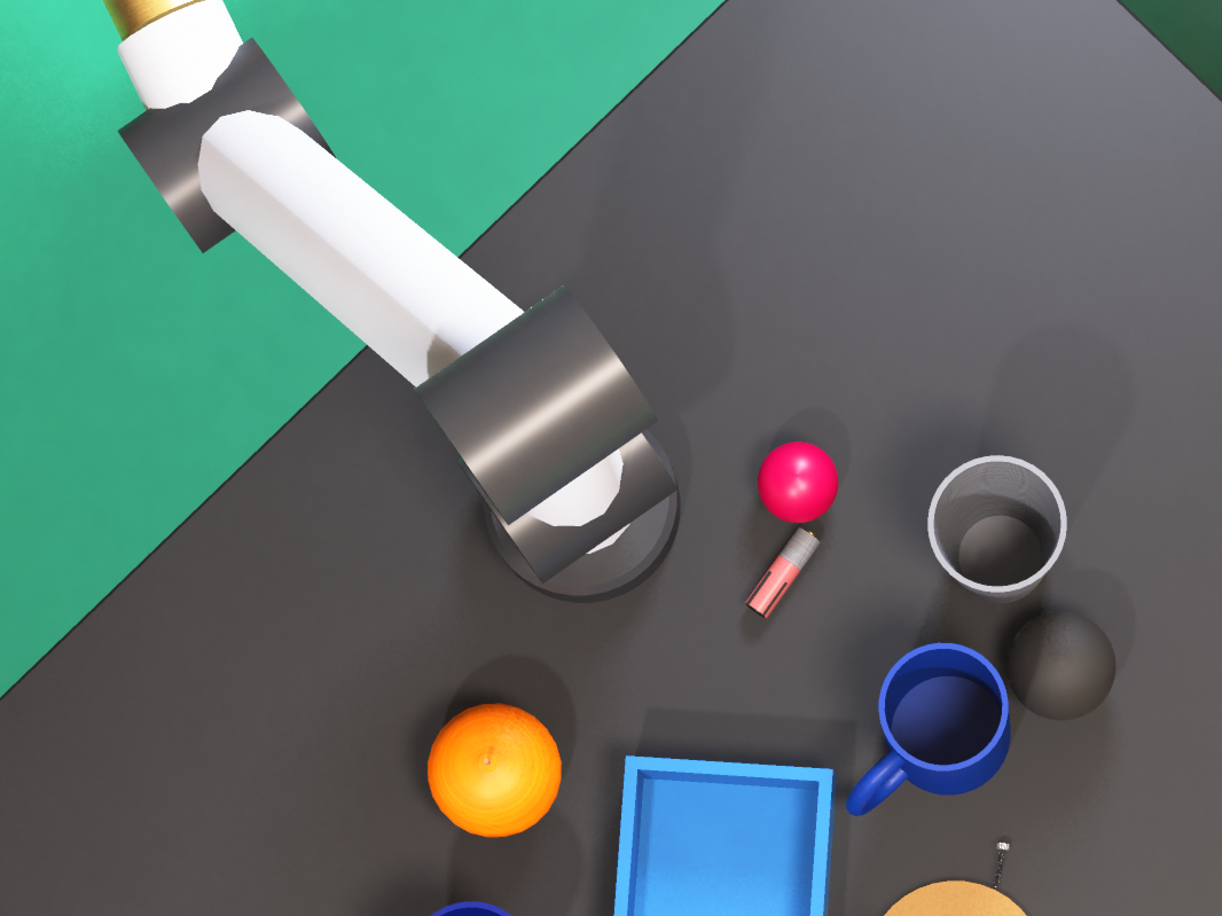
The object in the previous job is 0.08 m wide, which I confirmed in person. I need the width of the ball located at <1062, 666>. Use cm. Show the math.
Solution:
Distance ≈ 292.2 cm
Edges: (1007, 671), (1114, 660)
Size in the image = sqrt((1114 - 1007)^2 + (671 - 660)^2) = 108 px
Focal length ≈ 5630 px
Real size = distance * size in the image / focal length = 292.2 * 108 / 5630 = 5.6 cm
